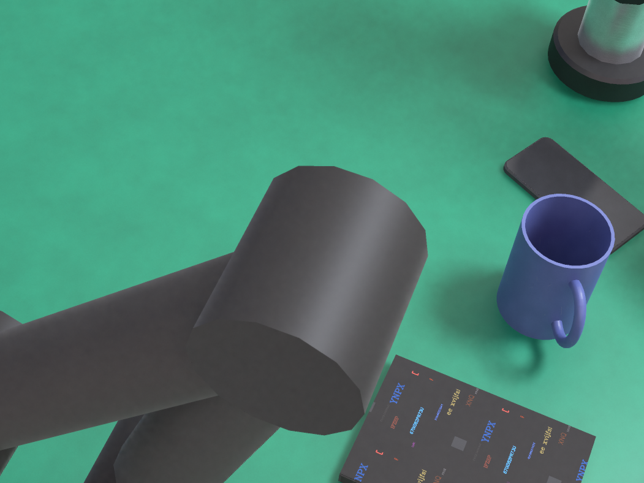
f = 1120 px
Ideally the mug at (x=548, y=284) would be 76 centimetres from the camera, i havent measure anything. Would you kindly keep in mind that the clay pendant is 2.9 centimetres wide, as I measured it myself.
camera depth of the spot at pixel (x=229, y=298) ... 48.4 centimetres
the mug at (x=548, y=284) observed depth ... 95.5 centimetres
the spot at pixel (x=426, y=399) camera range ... 96.3 centimetres
